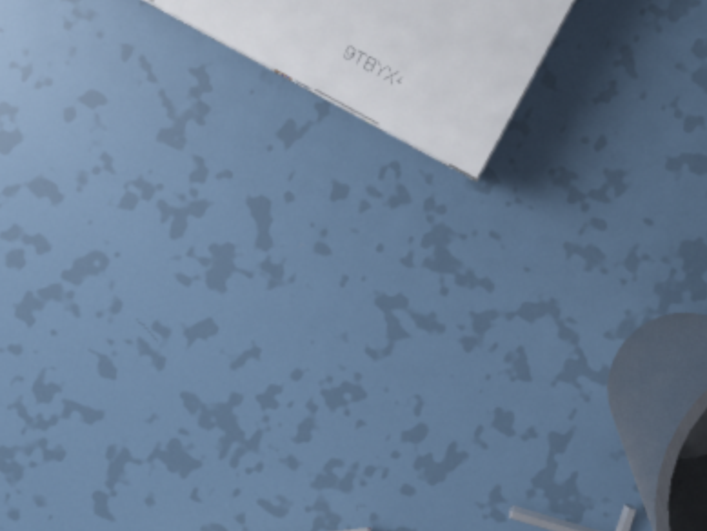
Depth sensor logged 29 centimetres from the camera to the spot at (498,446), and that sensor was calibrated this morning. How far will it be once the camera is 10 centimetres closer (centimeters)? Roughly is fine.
That comes to 19 centimetres.

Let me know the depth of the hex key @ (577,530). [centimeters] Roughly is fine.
That's 29 centimetres.

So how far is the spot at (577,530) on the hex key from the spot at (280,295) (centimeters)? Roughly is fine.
Straight line: 13 centimetres.

